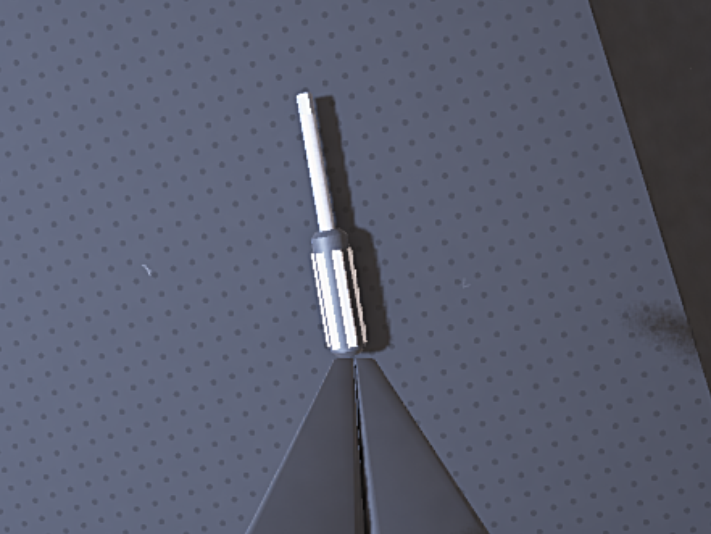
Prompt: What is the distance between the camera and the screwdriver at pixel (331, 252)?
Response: The screwdriver at pixel (331, 252) is at a depth of 28.3 cm.

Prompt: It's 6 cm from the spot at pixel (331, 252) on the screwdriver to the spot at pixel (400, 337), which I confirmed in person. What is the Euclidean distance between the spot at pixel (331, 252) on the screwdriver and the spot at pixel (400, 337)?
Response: The straight-line distance between the spot at pixel (331, 252) on the screwdriver and the spot at pixel (400, 337) is 6 cm.

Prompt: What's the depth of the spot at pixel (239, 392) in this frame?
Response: The camera sees the spot at pixel (239, 392) at a depth of 32.3 cm.

